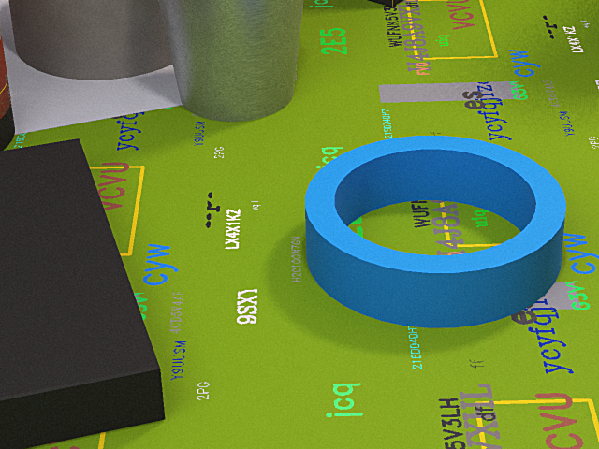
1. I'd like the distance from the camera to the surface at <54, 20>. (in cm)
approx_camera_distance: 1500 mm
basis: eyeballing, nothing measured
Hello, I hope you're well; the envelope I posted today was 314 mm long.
69.4 cm.
